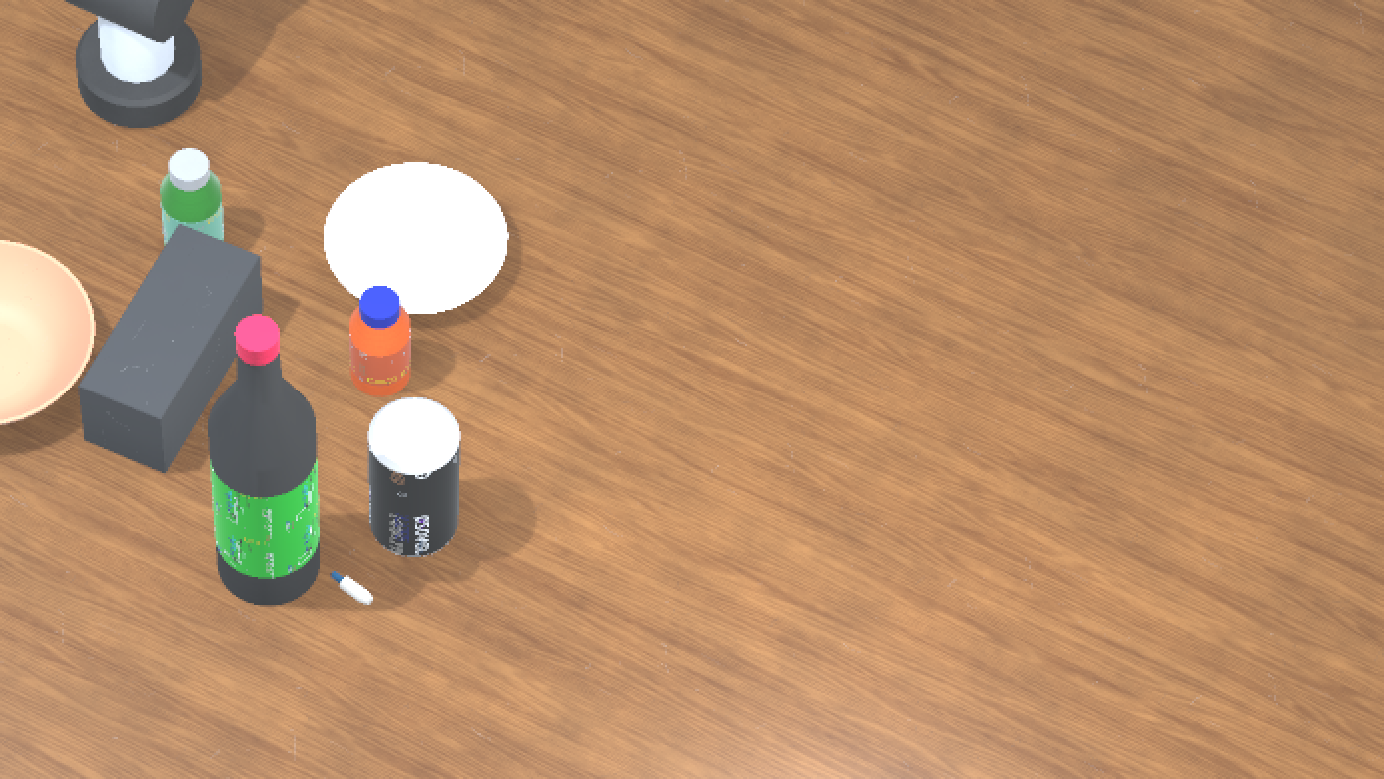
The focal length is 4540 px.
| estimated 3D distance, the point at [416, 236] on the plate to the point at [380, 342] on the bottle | 16 centimeters |
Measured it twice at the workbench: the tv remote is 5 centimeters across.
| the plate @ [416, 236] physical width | 14 centimeters |
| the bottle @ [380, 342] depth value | 336 centimeters |
